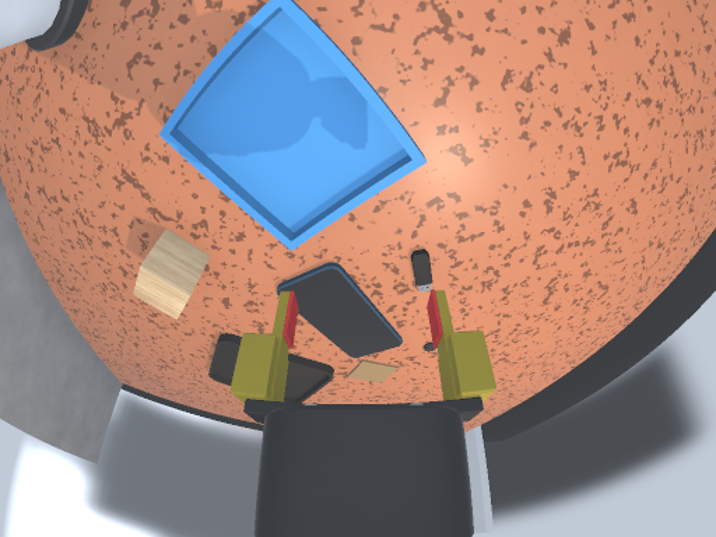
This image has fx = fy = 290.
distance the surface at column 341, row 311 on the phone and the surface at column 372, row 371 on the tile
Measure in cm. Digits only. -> 16
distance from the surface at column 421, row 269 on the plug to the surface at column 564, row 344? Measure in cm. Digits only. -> 33.6
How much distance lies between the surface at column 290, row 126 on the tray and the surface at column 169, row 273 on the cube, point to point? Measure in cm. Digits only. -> 16.3
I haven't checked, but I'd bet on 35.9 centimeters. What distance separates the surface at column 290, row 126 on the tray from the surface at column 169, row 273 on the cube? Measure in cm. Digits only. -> 16.3
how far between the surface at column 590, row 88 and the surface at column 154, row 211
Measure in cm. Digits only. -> 38.7
